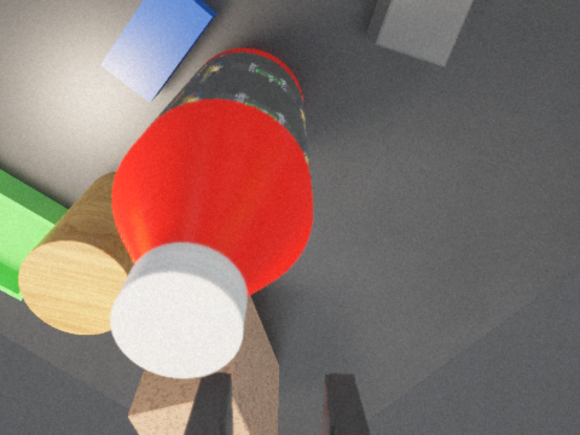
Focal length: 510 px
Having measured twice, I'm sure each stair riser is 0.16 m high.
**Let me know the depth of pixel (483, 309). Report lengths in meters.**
0.354

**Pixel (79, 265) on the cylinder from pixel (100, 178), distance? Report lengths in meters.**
0.084

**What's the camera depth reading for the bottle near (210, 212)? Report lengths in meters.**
0.133

